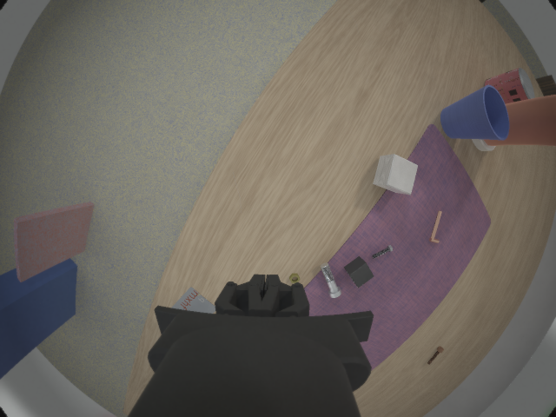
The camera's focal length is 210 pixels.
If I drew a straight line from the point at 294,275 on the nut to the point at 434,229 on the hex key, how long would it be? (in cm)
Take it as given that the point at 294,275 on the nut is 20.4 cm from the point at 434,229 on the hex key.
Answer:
20.4 cm
